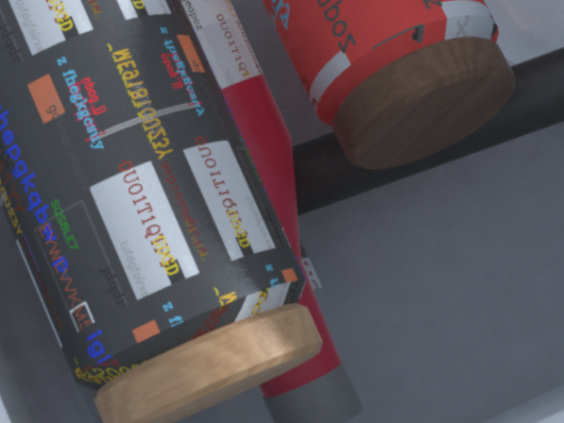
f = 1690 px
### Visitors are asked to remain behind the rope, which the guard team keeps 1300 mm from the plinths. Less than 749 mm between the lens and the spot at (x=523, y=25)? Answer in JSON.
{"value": true}

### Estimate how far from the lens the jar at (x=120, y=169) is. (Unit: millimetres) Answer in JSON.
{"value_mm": 458}

